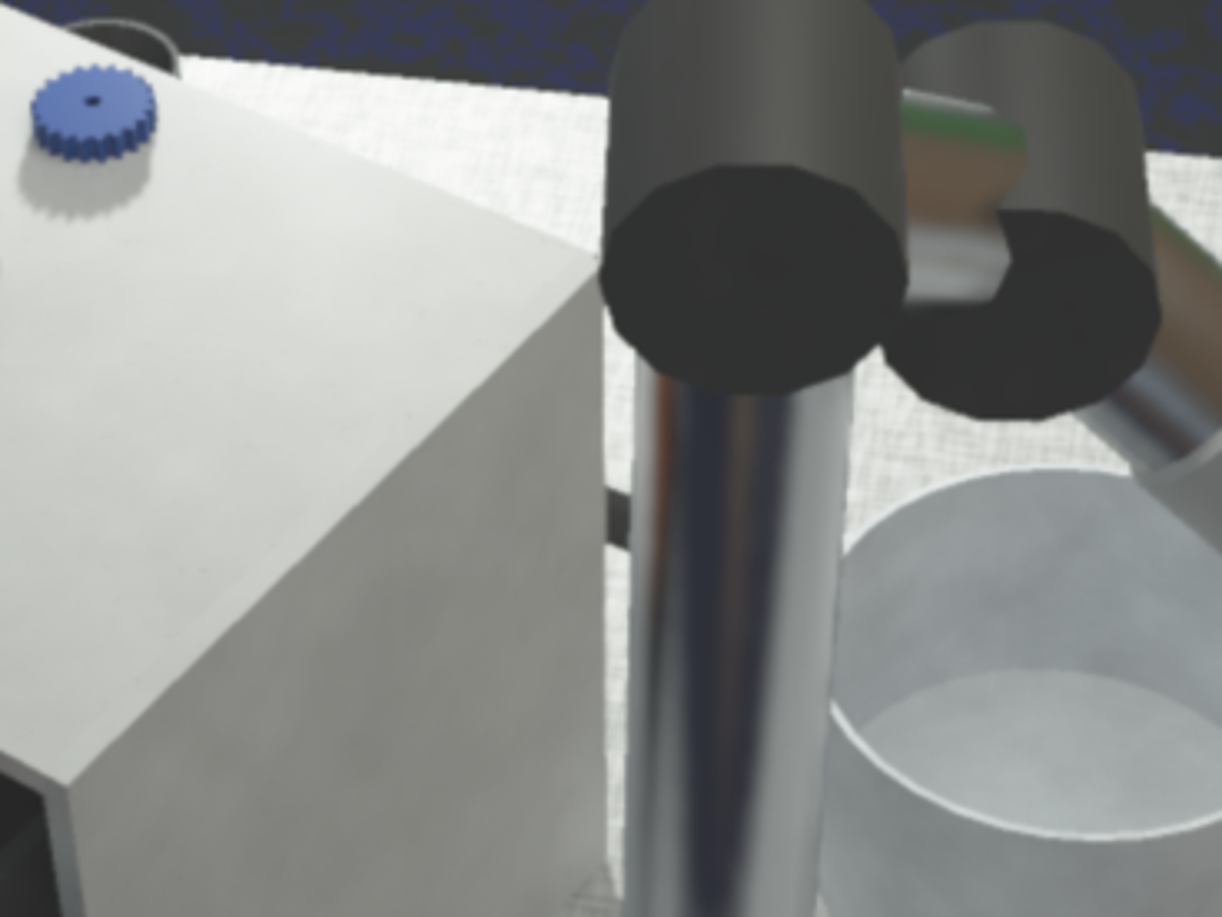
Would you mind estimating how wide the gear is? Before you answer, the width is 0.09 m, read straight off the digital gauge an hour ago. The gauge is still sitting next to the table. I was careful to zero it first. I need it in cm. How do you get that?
Real size = 9.0 cm (your figure)
Answer: 9.0 cm
